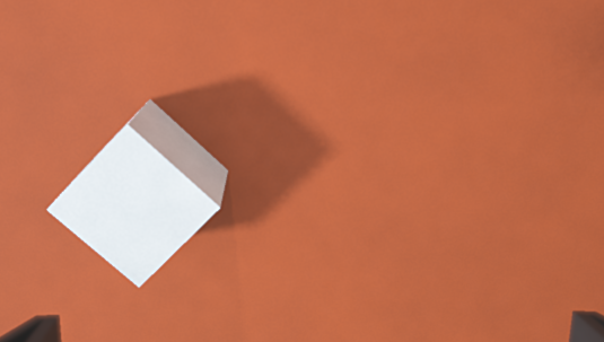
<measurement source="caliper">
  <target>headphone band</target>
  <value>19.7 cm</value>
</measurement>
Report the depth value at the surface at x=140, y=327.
~24.5 cm
